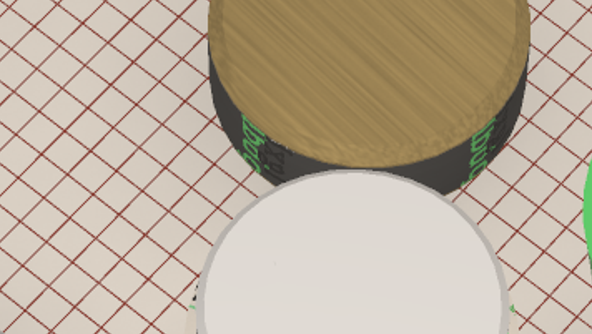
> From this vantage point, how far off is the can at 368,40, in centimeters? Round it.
106 centimetres
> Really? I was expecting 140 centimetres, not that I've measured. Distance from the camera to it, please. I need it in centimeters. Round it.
106 centimetres
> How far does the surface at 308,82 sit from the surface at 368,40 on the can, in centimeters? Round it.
2 centimetres
